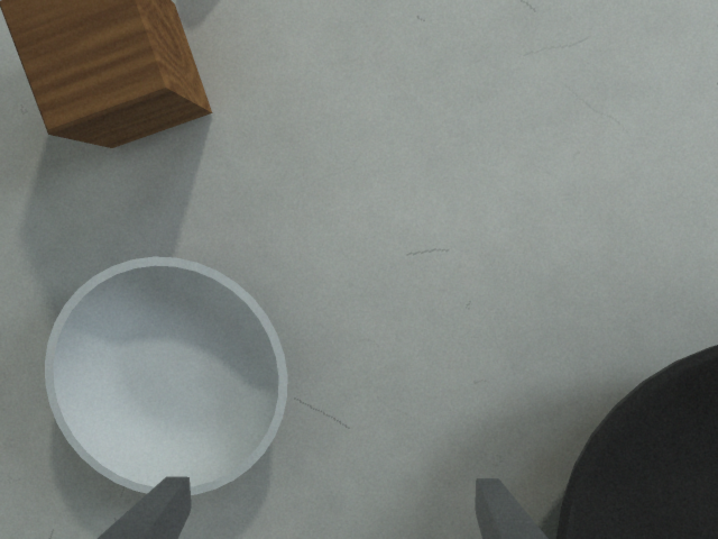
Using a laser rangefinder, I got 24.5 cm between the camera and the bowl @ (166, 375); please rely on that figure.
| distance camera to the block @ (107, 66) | 18.8 cm |
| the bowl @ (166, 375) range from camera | 24.5 cm |
